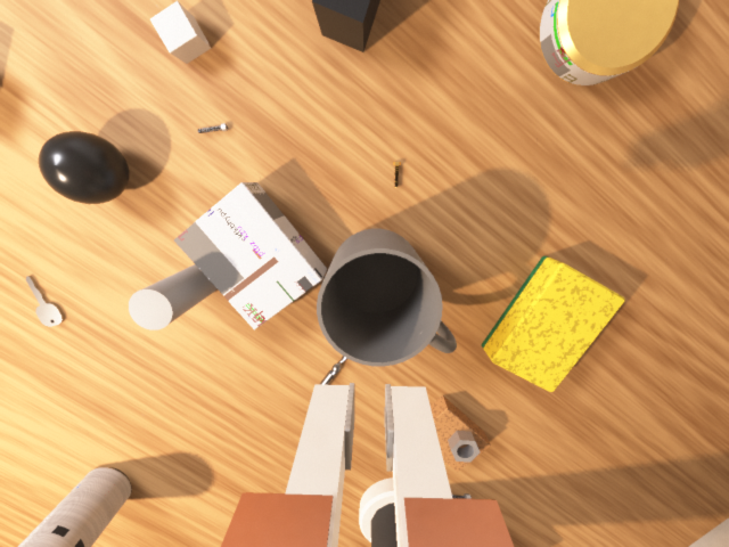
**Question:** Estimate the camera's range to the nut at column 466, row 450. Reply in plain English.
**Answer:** Looks like 343 mm.

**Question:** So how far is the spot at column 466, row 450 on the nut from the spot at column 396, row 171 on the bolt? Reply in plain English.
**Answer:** The distance is about 286 mm.

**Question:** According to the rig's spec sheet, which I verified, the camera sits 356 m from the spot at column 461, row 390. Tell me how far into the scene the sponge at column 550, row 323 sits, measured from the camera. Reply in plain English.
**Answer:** It's roughly 300 mm from the lens.

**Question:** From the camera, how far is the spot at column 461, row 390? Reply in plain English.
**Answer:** 356 m can't be right. It looks like about 356 mm.

